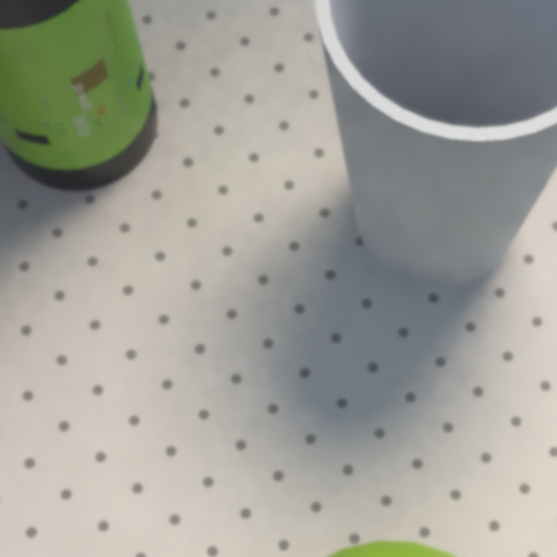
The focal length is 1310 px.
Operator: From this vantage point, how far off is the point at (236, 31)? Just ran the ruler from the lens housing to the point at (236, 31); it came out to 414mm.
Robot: 414mm
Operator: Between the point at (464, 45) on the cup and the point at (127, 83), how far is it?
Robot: about 90mm
